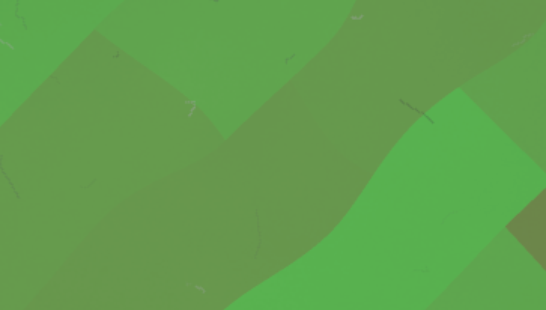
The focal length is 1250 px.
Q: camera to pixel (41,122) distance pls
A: 22.1 cm
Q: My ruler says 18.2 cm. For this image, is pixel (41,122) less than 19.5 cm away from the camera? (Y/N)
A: Y
